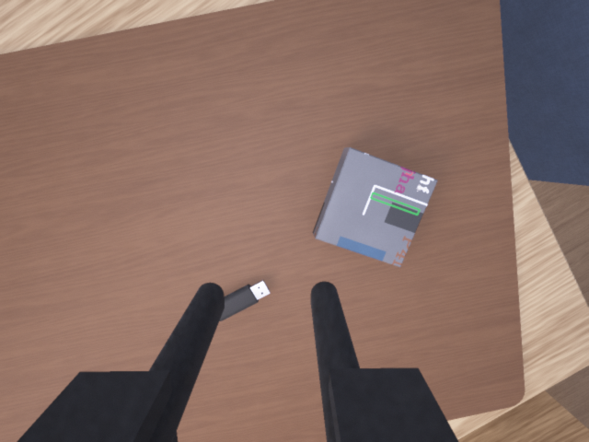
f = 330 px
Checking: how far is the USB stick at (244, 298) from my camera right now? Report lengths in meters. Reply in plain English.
The camera sees the USB stick at (244, 298) at a depth of 0.268 meters.
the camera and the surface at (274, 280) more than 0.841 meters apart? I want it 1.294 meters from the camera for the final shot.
nope
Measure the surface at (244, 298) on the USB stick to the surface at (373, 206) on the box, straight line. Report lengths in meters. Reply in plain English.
The vector from the surface at (244, 298) on the USB stick to the surface at (373, 206) on the box has a length of 0.124 meters.
